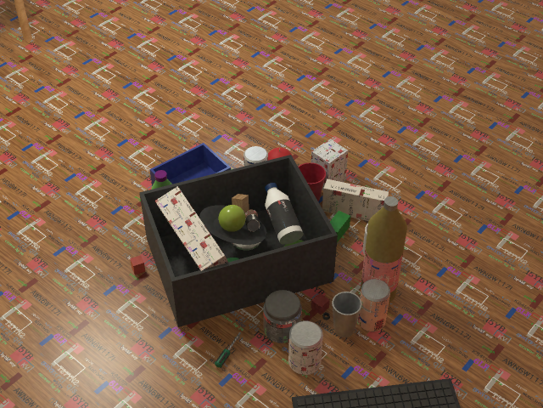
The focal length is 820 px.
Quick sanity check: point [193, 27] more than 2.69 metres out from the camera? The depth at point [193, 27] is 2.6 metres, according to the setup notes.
No

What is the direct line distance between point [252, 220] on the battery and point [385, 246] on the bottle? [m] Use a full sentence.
The direct distance between point [252, 220] on the battery and point [385, 246] on the bottle works out to 0.31 metres.

